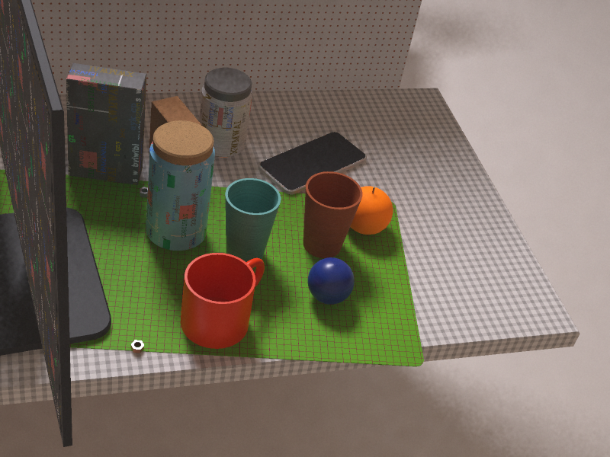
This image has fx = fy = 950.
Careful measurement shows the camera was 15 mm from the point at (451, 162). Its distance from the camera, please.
About 1420 mm, going by the photo. Is 15 mm a typo?

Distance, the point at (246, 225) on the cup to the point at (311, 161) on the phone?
251 mm.

